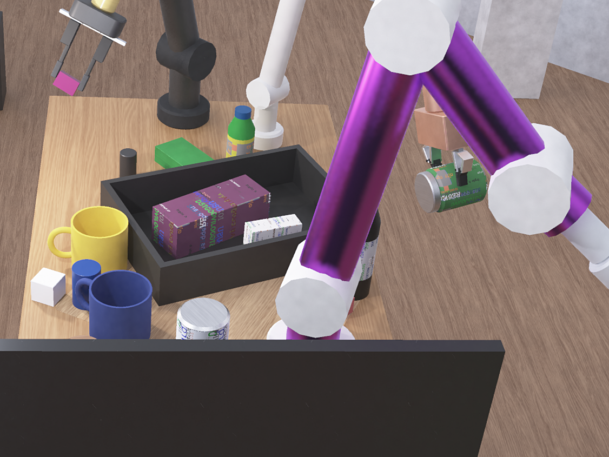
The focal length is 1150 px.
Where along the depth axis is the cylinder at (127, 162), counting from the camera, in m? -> 2.04
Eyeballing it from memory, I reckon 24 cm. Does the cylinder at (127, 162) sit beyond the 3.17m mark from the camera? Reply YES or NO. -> NO.
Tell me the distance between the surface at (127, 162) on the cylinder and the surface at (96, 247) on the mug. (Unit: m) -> 0.29
